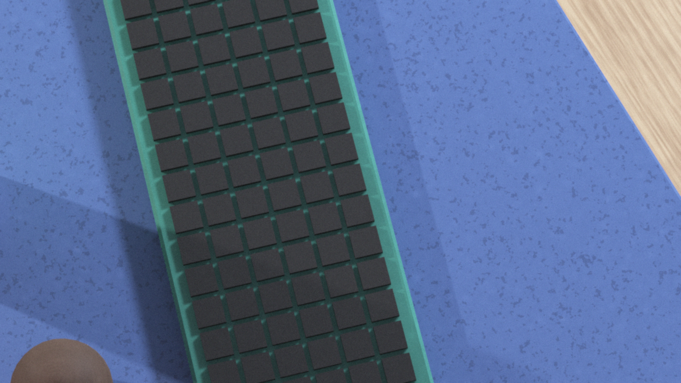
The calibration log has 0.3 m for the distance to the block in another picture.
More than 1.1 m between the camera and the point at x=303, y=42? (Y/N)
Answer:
Y
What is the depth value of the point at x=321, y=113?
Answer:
The point at x=321, y=113 sits about 1.5 m away.
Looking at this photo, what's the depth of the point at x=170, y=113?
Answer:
Around 1.5 m.
